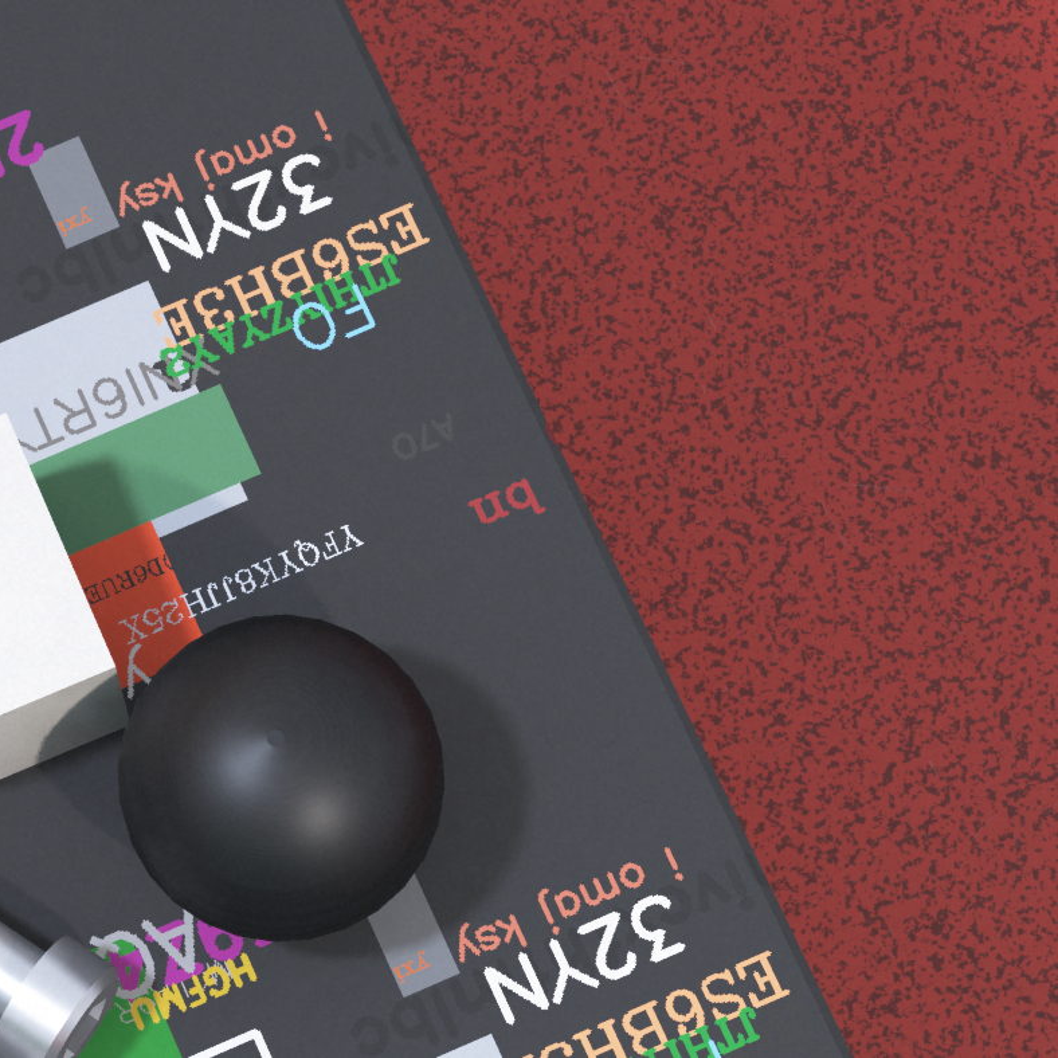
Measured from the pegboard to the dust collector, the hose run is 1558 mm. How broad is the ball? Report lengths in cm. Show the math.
Depth ≈ 75.9 cm
Opposite edges: (118, 778), (443, 778)
Span in the image = 443 - 118 = 325 px
Focal length ≈ 4440 px
Real span = depth × span in the image / focal length = 75.9 × 325 / 4440 = 5.6 cm
